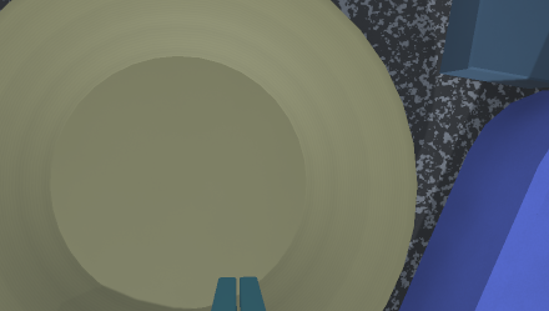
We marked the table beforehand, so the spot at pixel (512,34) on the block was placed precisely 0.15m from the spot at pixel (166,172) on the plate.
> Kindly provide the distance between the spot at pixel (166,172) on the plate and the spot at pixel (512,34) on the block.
0.15m
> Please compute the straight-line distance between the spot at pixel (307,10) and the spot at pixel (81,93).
0.1m
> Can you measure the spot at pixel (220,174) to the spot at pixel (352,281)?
0.071m
